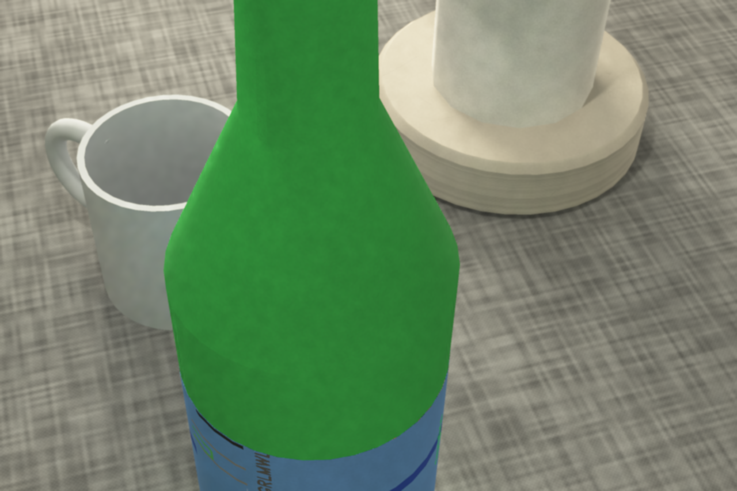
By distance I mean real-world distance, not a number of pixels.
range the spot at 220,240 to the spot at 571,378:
27.4 centimeters.
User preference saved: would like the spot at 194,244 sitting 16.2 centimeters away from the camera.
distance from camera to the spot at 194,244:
26.9 centimeters.
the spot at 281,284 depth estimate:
25.7 centimeters.
